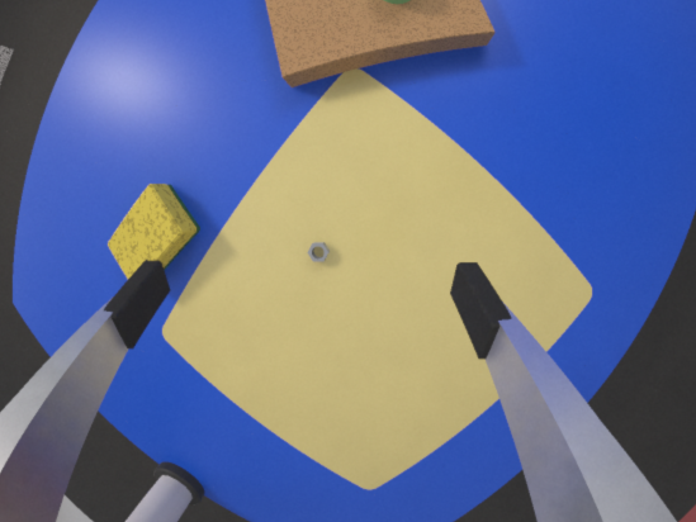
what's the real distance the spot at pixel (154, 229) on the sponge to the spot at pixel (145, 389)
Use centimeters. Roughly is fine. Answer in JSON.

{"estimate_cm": 25}

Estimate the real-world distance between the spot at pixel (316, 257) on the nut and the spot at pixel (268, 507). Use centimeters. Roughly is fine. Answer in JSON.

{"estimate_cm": 40}

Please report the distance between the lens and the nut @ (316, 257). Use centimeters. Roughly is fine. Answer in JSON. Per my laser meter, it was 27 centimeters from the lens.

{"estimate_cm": 27}

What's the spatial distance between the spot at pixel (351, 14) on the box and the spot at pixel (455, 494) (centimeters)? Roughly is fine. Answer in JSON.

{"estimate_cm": 54}

